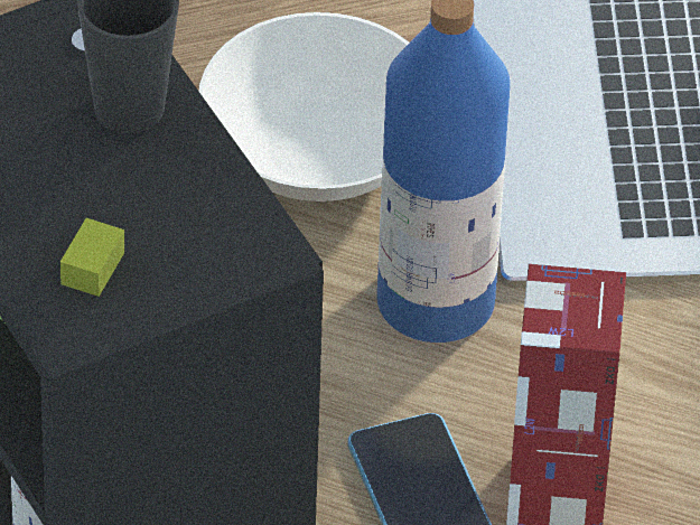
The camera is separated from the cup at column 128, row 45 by 3.35m.
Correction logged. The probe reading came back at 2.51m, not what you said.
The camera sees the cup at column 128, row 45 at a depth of 2.51m.
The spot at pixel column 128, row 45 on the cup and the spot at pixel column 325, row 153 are 0.4m apart.
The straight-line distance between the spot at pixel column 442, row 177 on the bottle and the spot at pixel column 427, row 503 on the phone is 0.18m.
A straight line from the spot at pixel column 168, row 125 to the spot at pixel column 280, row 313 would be 0.12m long.
